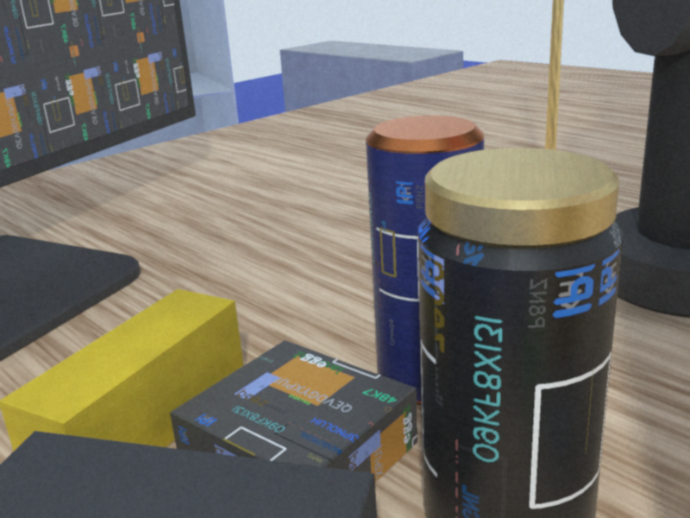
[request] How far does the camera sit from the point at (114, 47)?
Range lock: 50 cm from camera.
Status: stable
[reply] 50 cm
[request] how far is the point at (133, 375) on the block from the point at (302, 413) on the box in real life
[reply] about 6 cm
